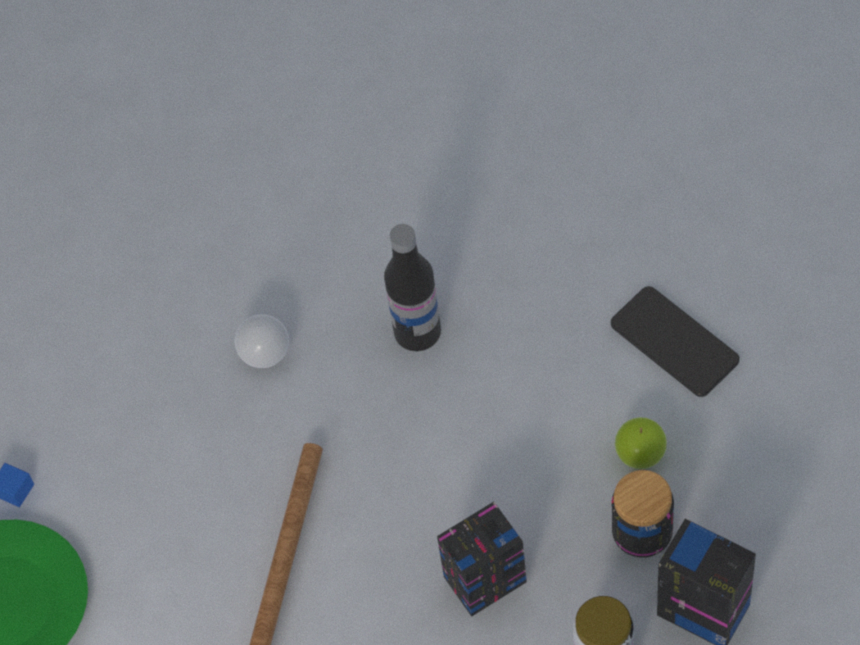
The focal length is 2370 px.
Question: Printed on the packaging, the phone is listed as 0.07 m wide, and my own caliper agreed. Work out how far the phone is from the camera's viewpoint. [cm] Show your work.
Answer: Actual size: about 7.0 cm (given)
Edges: (657, 363), (692, 319)
Size in pixels = sqrt((692 - 657)^2 + (363 - 319)^2) = 56 px
Distance from the camera = focal length * actual size / size in pixels = 2370 * 7.0 / 56 = 296.2 cm
